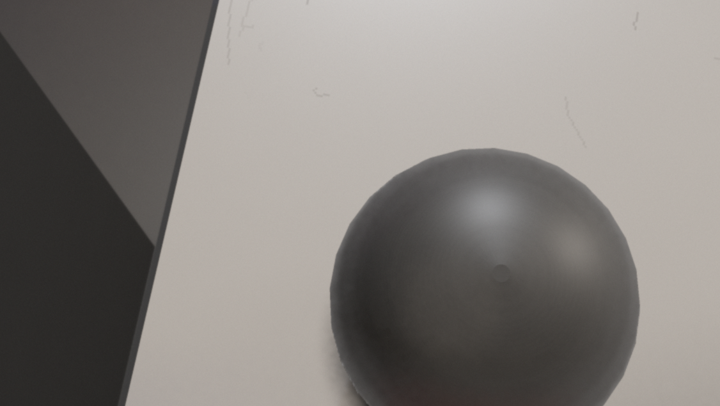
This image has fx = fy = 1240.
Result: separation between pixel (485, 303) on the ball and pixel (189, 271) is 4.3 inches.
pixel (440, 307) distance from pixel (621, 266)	1.8 inches.
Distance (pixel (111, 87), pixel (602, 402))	50.1 inches.
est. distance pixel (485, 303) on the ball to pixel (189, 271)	4.3 inches.
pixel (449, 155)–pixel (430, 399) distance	2.4 inches.
